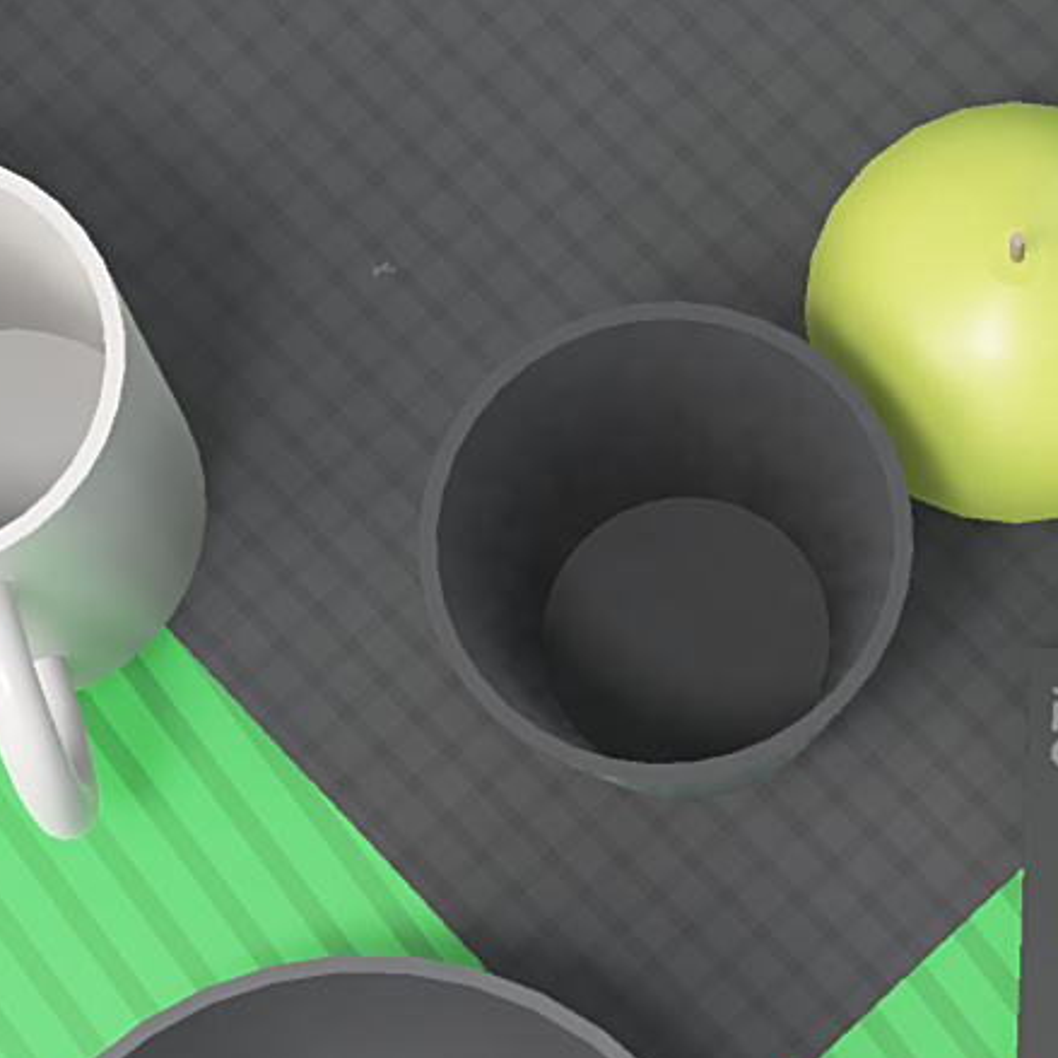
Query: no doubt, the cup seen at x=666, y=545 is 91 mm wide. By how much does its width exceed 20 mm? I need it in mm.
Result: That would be 71 mm.
